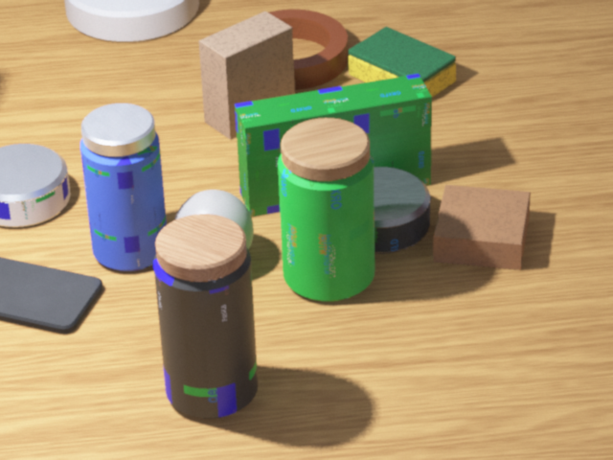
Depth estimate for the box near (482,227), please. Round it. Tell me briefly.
1.7 m or so.
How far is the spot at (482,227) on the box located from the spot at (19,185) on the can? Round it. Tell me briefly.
Estimated: 0.4 m.
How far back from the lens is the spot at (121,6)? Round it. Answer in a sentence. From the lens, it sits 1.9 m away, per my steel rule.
No need to estimate: it's 1.9 m.
